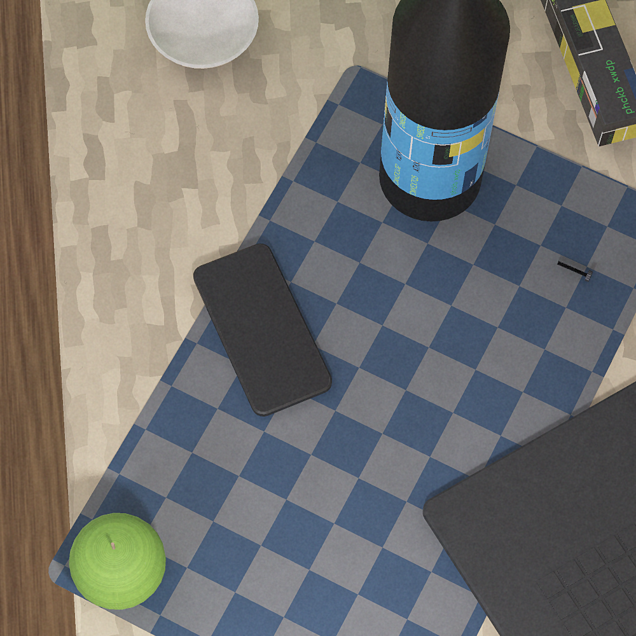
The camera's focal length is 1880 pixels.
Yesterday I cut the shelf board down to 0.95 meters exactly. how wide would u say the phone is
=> 0.07 meters
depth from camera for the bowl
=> 1.67 meters
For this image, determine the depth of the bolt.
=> 1.57 meters
